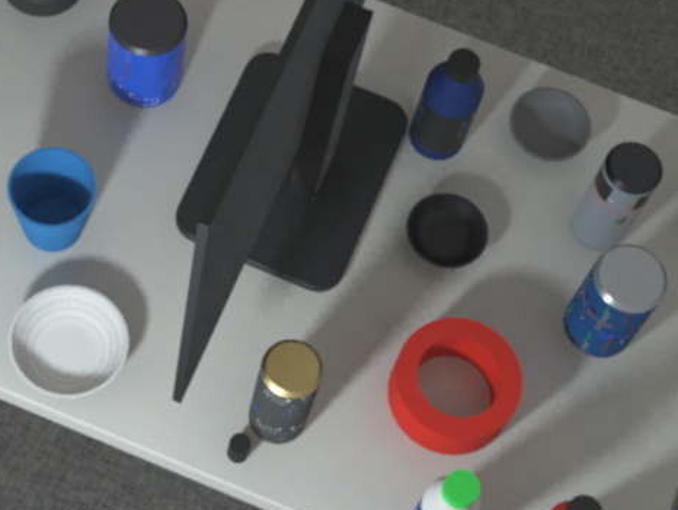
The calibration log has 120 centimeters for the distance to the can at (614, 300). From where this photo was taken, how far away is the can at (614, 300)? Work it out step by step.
Depth = 120.0 cm (your figure)
No estimate is needed, so the answer is 120.0 cm.
